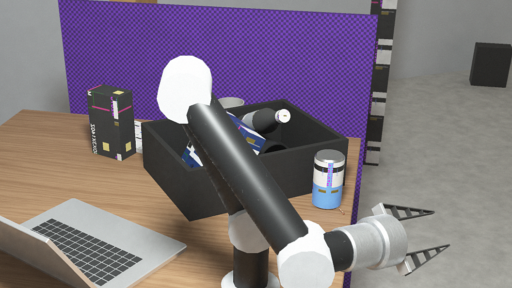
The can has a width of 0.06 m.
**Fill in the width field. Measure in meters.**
0.06 m

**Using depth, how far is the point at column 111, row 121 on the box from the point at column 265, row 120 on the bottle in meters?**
0.37 m

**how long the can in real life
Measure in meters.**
0.13 m

